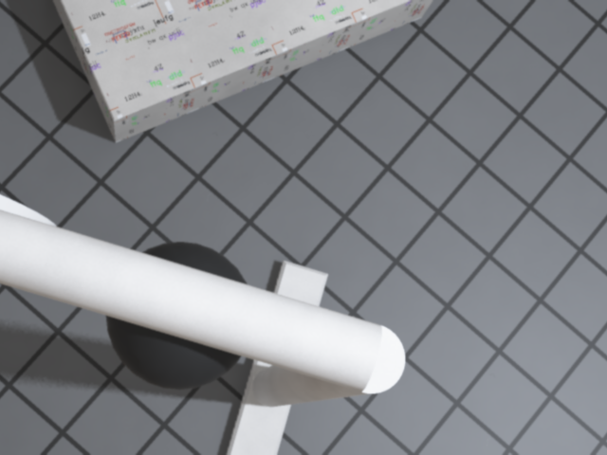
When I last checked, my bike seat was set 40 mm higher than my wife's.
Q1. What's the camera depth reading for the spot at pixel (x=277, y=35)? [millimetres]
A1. Around 728 mm.

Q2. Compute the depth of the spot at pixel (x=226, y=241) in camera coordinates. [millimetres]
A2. Around 761 mm.

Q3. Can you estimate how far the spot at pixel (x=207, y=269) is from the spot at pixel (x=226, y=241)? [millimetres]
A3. Around 329 mm.

